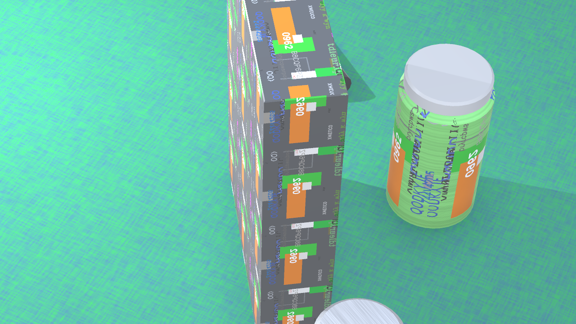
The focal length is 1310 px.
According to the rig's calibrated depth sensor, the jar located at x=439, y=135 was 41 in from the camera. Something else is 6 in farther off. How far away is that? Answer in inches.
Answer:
It works out to 47 in.
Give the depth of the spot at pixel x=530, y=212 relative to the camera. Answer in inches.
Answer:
The z-distance from the camera to the spot at pixel x=530, y=212 is 45.3 in.
